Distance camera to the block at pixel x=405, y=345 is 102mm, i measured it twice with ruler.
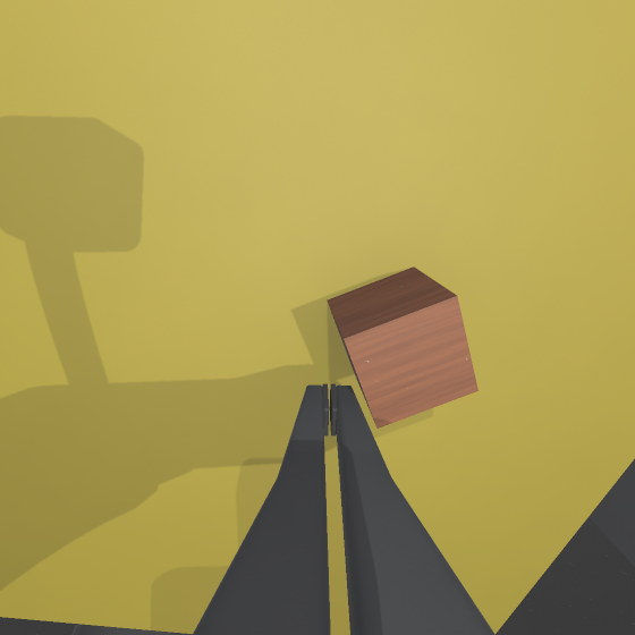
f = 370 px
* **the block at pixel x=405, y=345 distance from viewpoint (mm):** 102
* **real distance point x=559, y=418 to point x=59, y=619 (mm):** 244
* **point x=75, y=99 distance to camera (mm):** 100
